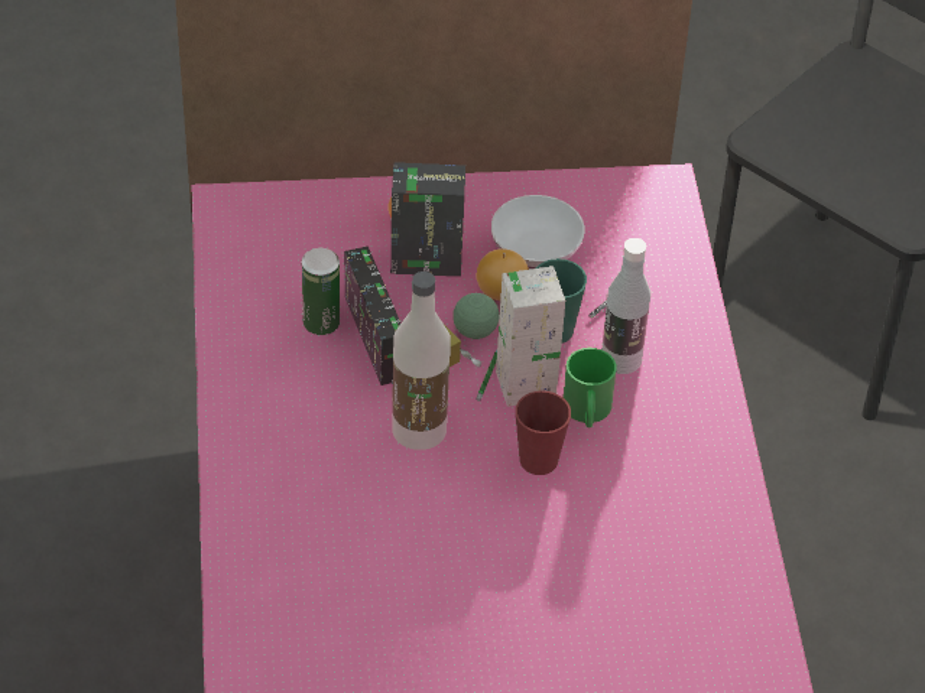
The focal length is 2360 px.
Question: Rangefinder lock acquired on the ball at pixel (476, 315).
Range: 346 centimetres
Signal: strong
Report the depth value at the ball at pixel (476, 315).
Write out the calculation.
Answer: Depth: about 346.0 cm (as stated)
No estimate is needed, so the answer is 346.0 cm.
